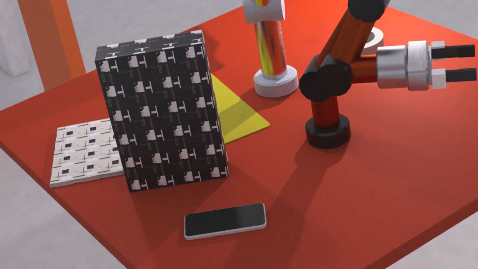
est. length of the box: 0.29 m
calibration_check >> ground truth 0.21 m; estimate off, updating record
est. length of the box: 0.21 m
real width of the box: 0.14 m
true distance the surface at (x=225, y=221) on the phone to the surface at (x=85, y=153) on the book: 0.3 m
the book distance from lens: 1.43 m
